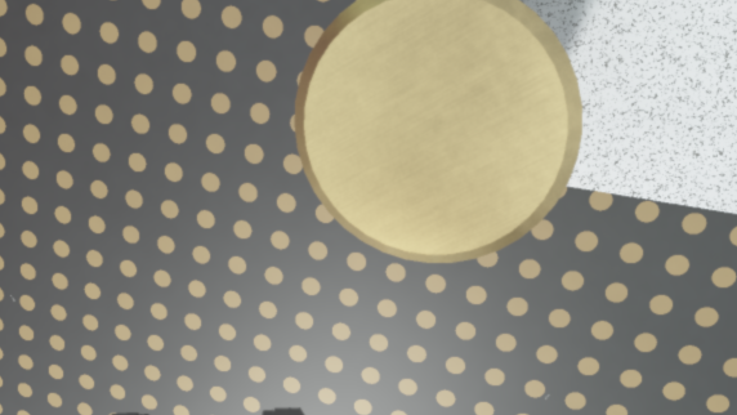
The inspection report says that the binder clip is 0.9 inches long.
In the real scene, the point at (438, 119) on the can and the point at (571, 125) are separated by 1.3 inches, point to point.
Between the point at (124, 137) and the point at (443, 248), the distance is 7.9 inches.
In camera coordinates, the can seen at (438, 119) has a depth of 5.6 inches.
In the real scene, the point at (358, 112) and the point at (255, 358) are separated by 7.9 inches, point to point.
